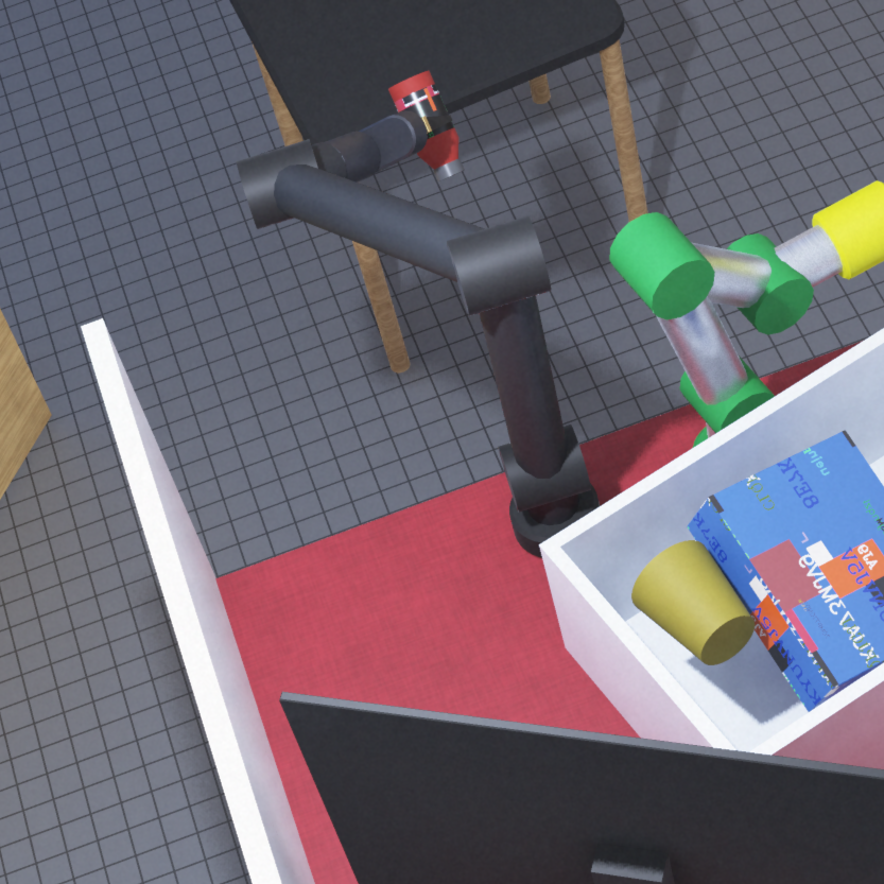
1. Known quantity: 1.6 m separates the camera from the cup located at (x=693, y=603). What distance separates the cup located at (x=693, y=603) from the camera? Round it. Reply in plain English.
The z-distance from the camera to the cup located at (x=693, y=603) is 1.6 m.
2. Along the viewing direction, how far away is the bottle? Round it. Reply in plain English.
The range from the camera to the bottle is 1.9 m.
